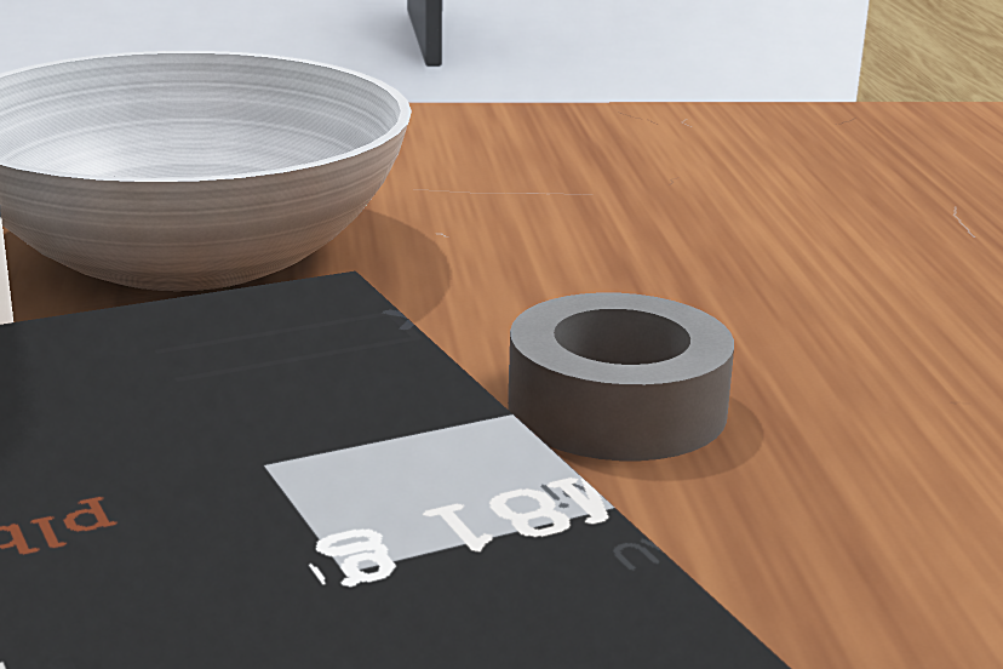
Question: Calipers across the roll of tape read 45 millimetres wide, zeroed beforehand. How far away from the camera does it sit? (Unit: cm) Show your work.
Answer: Actual size ~ 4.5 cm, as given
Edge pixels: (509, 372), (730, 381)
Apparent size = sqrt((730 - 509)**2 + (381 - 372)**2) = 221 px
Focal length ~ 1570 px
Distance from the camera = focal length * actual size / apparent size = 1570 * 4.5 / 221 = 32.0 cm
